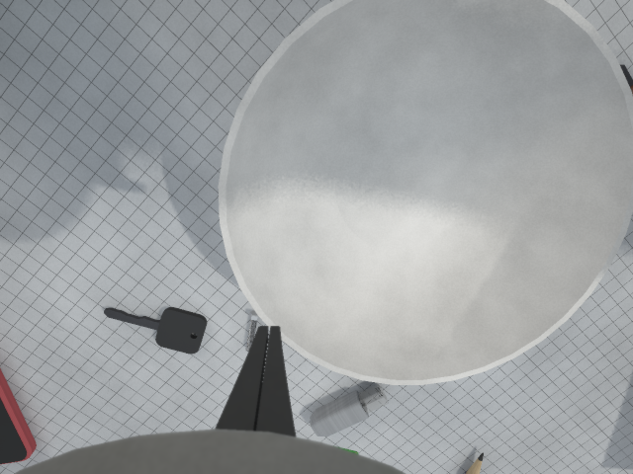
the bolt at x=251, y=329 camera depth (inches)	9.5
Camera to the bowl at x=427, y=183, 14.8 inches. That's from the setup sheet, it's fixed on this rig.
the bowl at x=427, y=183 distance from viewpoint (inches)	14.8
